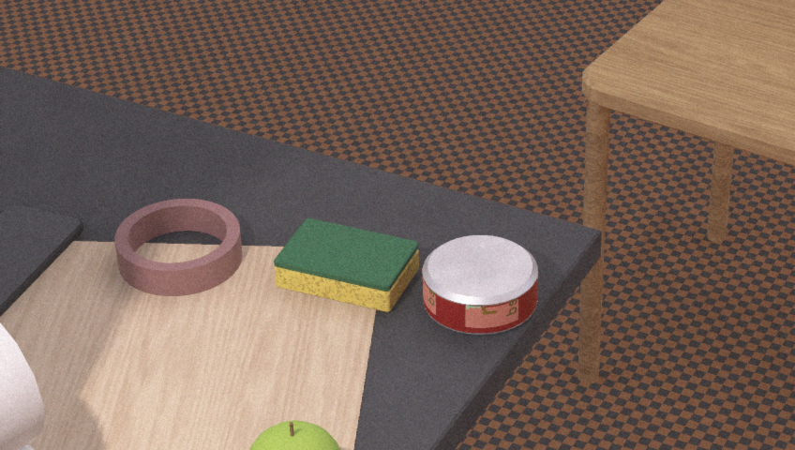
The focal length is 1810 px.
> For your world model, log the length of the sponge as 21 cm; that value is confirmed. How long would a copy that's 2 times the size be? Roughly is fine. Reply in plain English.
It works out to 42 cm.
